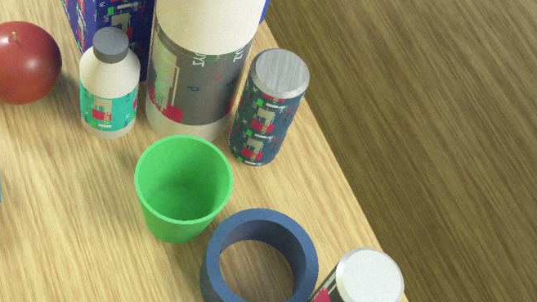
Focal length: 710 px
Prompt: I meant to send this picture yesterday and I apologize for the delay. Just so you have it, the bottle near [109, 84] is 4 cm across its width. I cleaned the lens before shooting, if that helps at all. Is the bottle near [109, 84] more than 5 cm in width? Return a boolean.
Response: False

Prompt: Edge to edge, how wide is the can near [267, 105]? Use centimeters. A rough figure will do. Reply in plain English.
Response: 4 cm wide.

